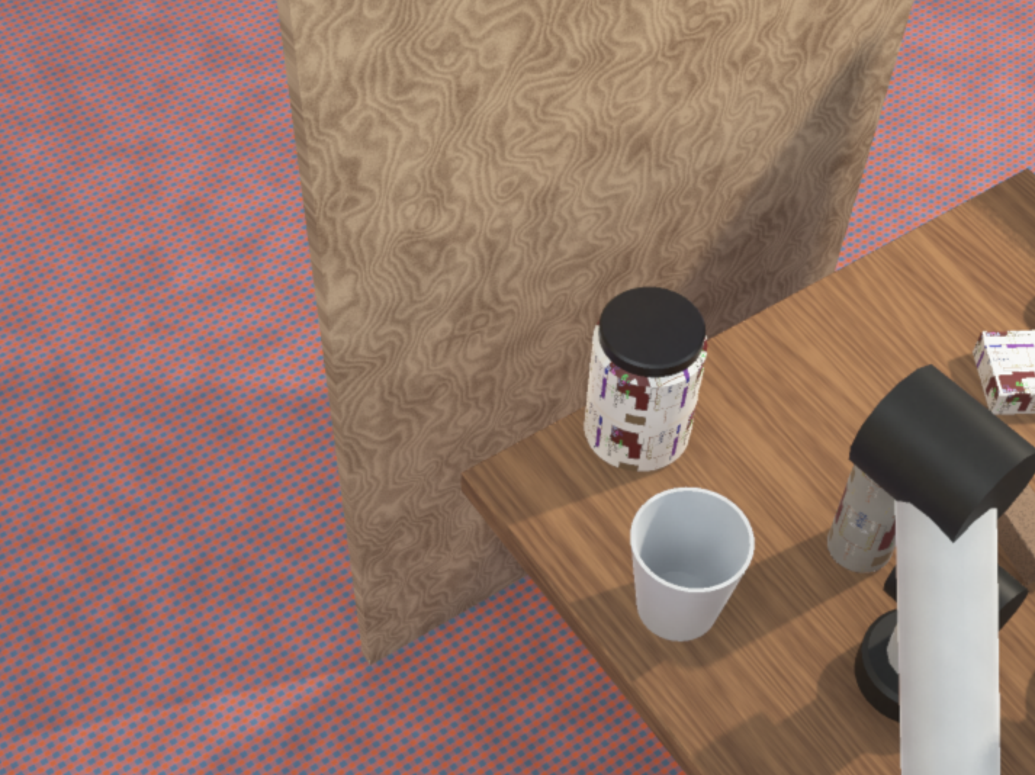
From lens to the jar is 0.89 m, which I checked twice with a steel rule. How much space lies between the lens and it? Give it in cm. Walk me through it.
Depth = 89.0 cm (from the question)
No estimate is needed, so the answer is 89.0 cm.
